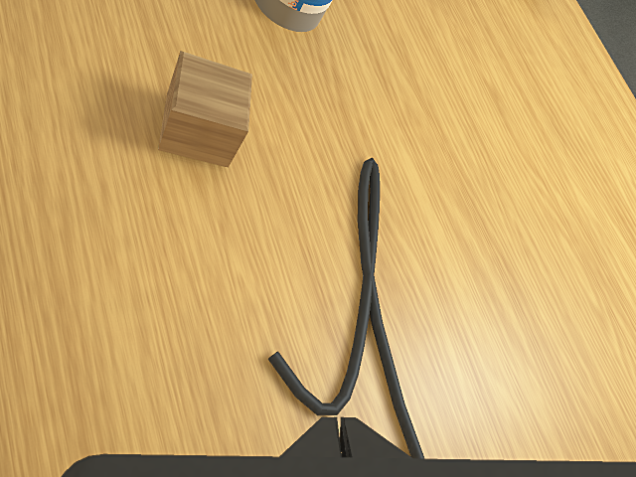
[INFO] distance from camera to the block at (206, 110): 217 mm
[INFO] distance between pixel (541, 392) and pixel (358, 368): 118 mm
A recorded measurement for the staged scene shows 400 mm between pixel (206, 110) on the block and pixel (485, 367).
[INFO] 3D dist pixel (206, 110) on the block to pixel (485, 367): 400 mm
